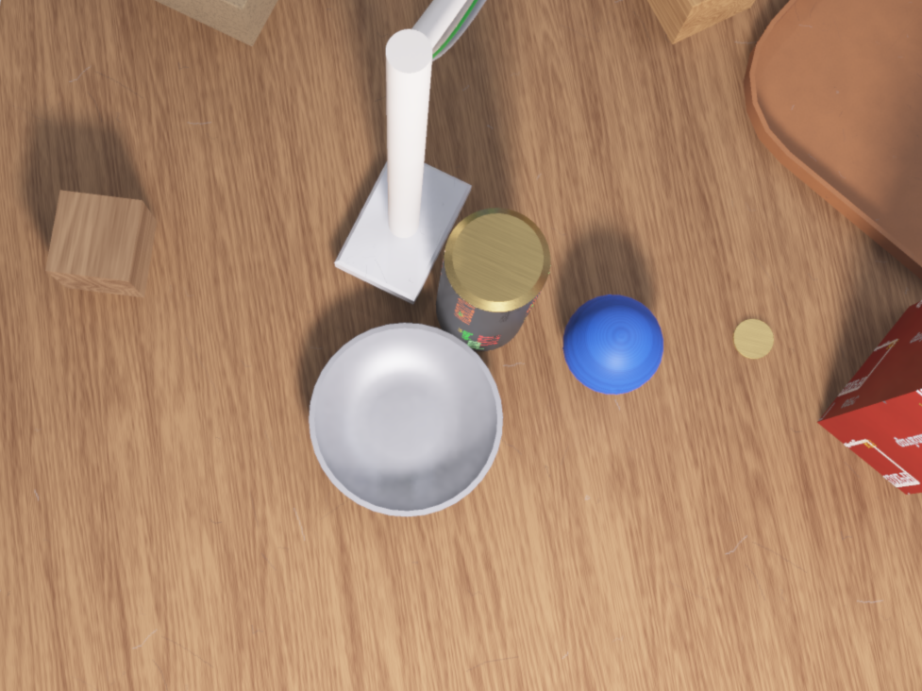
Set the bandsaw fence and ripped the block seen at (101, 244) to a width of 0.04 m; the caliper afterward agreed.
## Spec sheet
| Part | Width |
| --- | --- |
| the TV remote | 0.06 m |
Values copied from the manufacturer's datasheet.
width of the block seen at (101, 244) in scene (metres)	0.04
